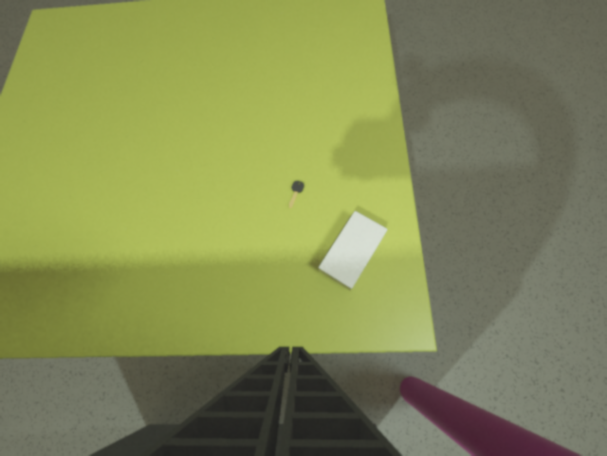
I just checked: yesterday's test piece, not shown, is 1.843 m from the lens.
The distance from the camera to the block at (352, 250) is 0.441 m.
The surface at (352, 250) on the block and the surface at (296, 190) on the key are 0.139 m apart.
